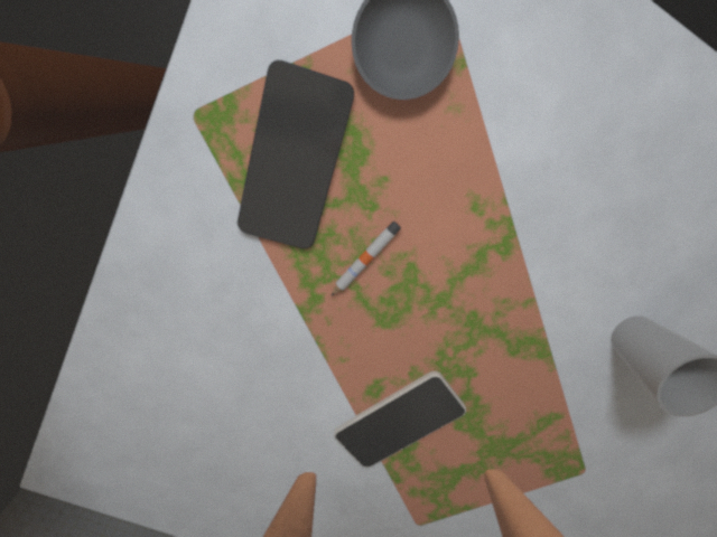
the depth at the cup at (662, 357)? 372 mm
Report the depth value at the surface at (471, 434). 491 mm
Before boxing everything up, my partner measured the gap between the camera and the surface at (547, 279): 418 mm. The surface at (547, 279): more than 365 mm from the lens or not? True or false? True
